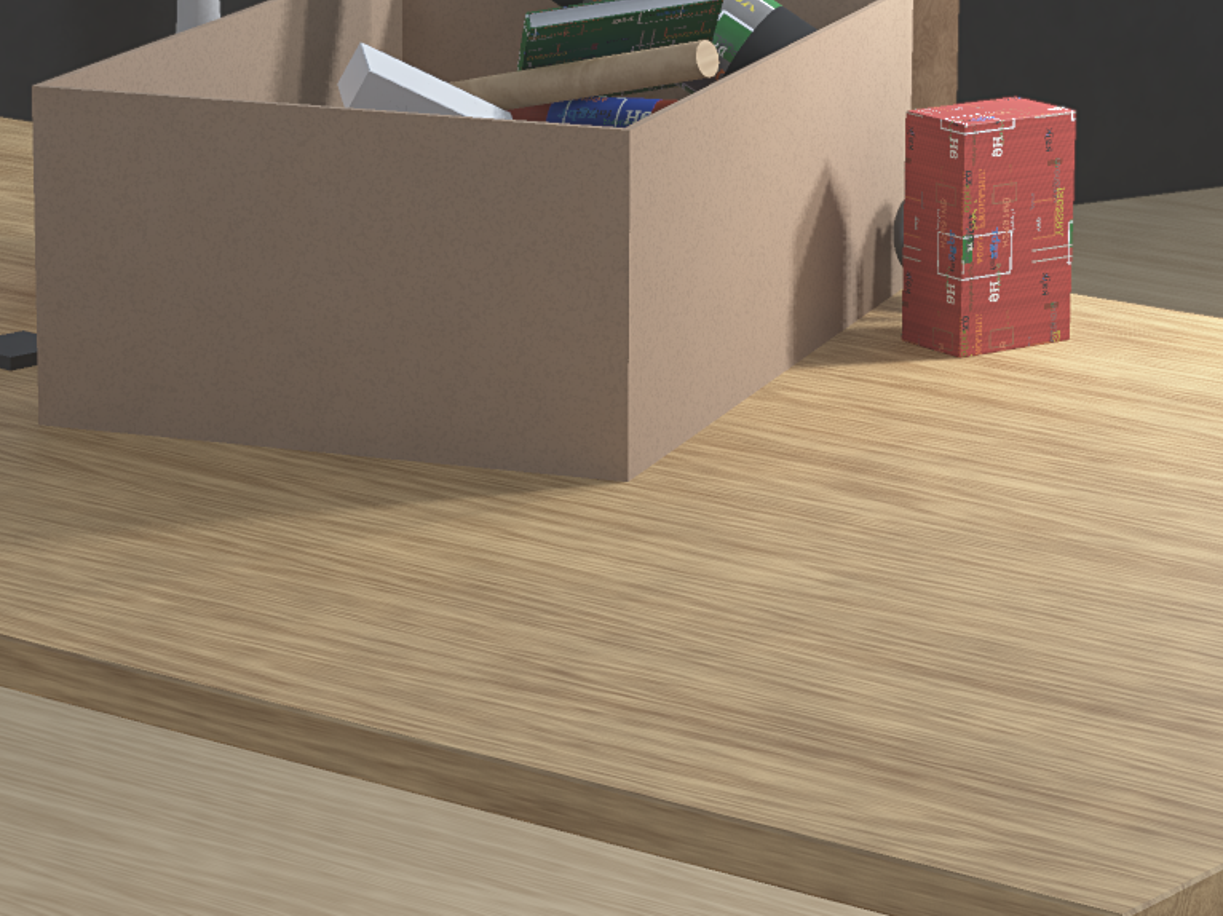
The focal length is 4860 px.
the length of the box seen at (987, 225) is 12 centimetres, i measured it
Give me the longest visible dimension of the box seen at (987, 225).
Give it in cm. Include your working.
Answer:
True span ≈ 12.0 cm (from the question)
No estimate is needed, so the answer is 12.0 cm.
